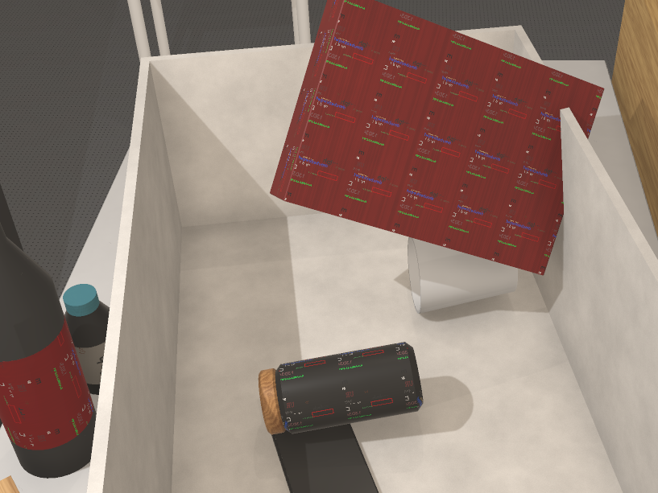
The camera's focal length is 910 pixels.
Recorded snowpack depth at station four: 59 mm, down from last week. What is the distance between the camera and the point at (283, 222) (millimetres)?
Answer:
About 1078 mm.
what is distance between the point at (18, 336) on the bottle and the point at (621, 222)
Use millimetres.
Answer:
About 474 mm.
